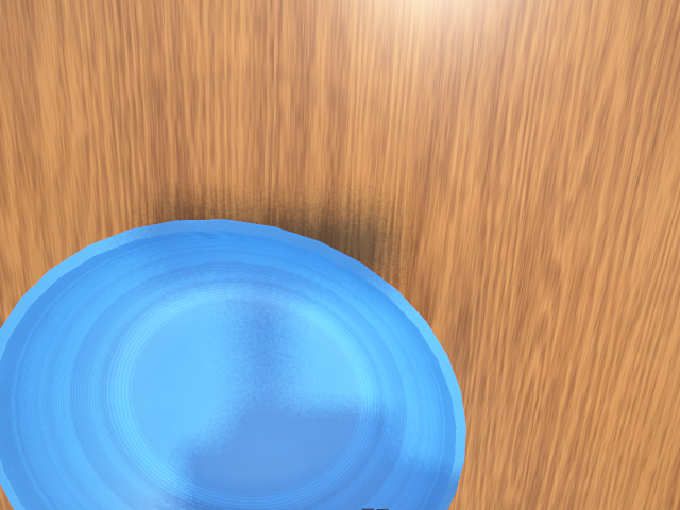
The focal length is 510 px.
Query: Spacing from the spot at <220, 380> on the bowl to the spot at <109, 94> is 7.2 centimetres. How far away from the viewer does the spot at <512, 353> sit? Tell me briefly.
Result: Depth: 13.1 centimetres.
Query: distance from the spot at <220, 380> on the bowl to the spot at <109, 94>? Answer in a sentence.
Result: It comes to 7.2 centimetres.
